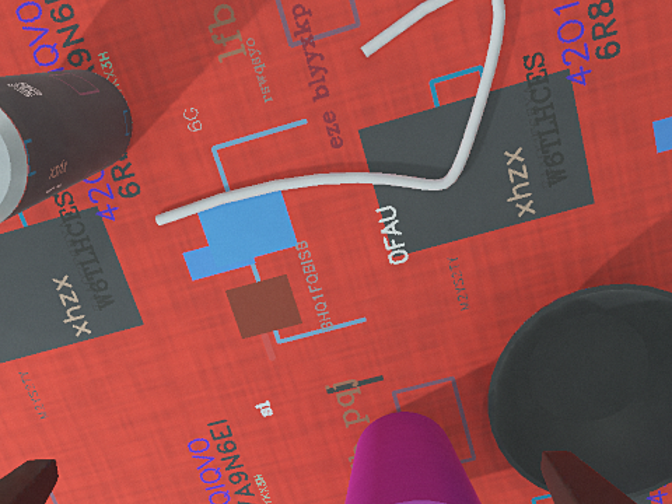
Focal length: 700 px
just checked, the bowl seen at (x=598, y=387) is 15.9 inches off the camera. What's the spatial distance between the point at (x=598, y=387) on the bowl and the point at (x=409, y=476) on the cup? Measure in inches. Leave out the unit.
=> 5.4
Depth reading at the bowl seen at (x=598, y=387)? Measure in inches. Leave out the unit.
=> 15.9
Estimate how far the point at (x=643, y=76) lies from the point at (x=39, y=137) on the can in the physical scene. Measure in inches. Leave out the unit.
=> 11.3
